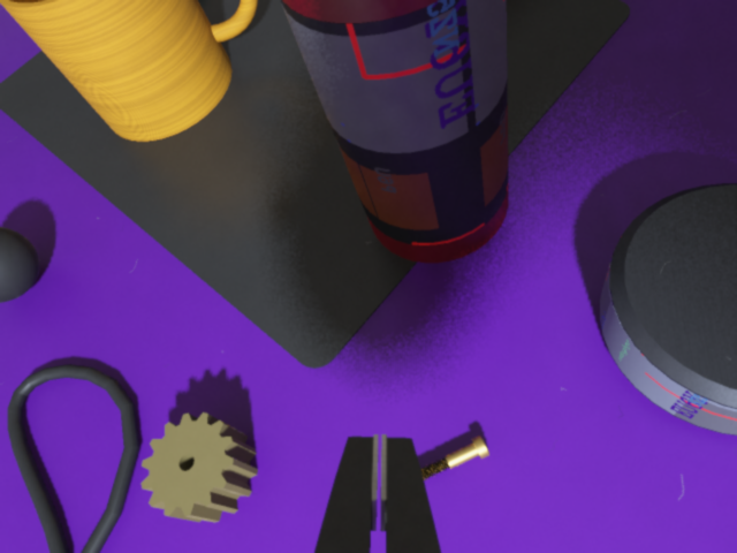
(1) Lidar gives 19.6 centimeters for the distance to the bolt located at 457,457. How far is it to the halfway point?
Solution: 9.8 centimeters.
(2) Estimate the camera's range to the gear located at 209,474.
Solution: About 19.8 centimeters.
